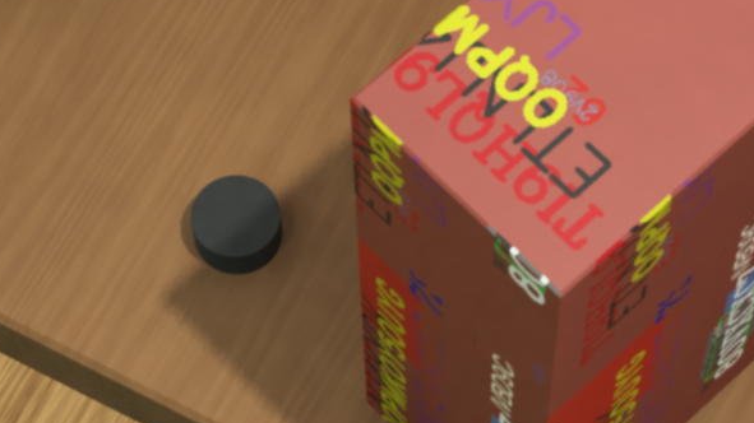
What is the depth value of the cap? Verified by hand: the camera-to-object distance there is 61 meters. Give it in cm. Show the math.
61 meters can't be right, so I'll go by the picture.
Real size ≈ 2.4 cm
Endpoints: (193, 231), (280, 218)
Size in the image = √((280 − 193)² + (231 − 218)²) = 88 px
Focal length ≈ 2960 px
Distance = focal length × real size ÷ size in the image = 2960 × 2.4 ÷ 88 = 80.7 cm
